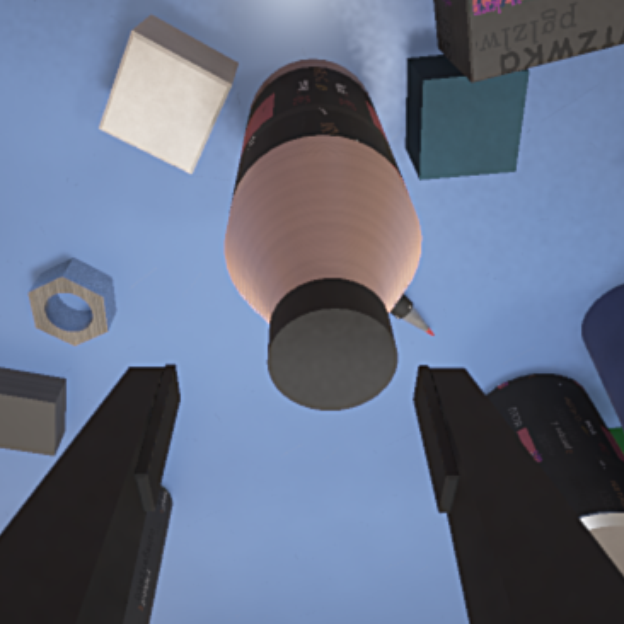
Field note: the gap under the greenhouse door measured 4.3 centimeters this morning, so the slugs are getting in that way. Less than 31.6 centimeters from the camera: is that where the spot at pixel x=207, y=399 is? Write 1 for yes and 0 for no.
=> 0
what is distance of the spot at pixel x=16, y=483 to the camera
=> The z-distance from the camera to the spot at pixel x=16, y=483 is 41.3 centimeters.
